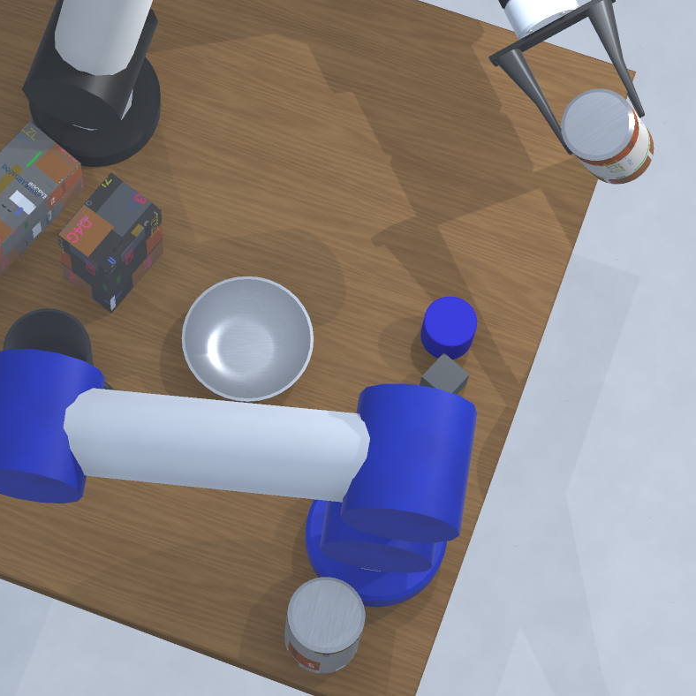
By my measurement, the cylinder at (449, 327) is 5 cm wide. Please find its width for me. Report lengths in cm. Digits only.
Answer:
5
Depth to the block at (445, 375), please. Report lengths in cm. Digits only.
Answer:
254
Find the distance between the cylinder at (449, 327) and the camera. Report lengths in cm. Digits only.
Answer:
254
